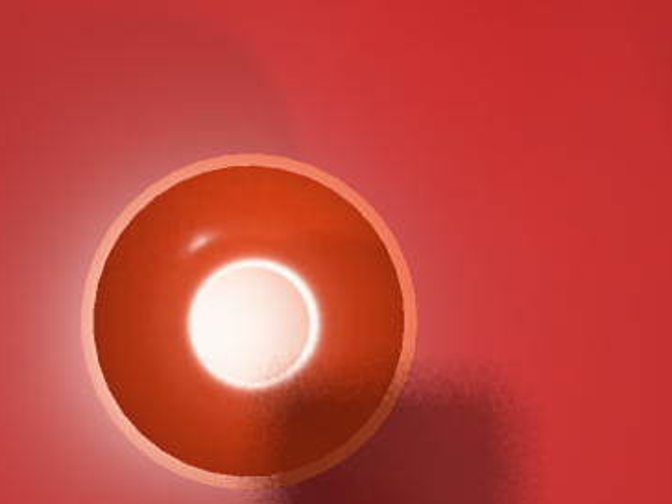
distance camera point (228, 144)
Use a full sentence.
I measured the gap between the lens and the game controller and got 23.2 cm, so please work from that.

The camera is separated from point (228, 144) by 24.9 cm.

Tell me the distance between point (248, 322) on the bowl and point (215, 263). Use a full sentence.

A string stretched from point (248, 322) on the bowl to point (215, 263) would measure 1.9 cm.

